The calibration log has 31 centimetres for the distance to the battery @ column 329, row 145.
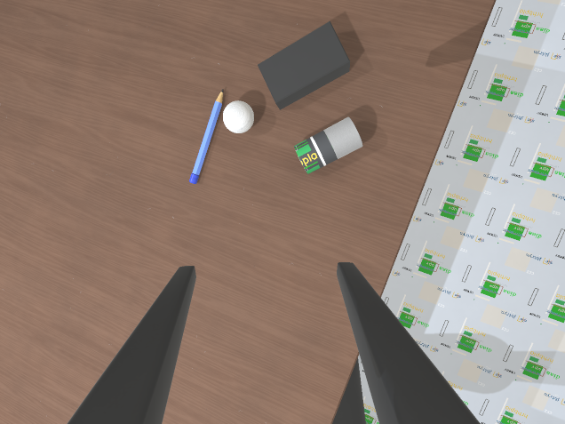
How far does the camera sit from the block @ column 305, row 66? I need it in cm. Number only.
32
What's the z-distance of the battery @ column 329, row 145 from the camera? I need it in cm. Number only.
31
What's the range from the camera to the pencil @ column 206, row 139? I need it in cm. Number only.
36
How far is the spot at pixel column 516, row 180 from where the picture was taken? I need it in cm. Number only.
86
